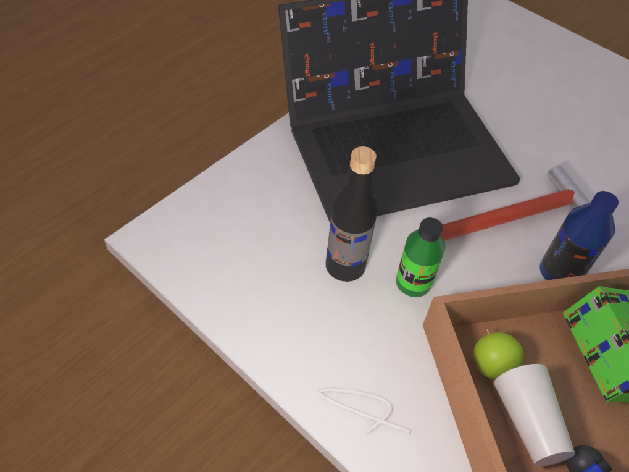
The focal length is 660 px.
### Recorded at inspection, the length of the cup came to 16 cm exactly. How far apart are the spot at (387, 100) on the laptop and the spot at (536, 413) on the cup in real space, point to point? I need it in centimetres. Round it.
The segment joining the spot at (387, 100) on the laptop and the spot at (536, 413) on the cup has a length of 83 cm.

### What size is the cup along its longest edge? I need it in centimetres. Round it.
The true length of the cup, not its pixel size, is 16 cm.

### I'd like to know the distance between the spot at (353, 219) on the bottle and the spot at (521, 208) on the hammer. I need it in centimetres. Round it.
As the crow flies, the spot at (353, 219) on the bottle to the spot at (521, 208) on the hammer is 45 cm.

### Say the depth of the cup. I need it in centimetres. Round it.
Relative to the camera, the cup sits at a depth of 108 cm.

